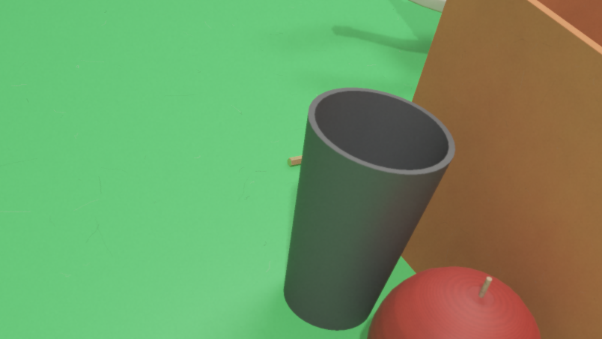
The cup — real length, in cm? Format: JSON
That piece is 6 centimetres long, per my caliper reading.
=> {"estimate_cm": 6}
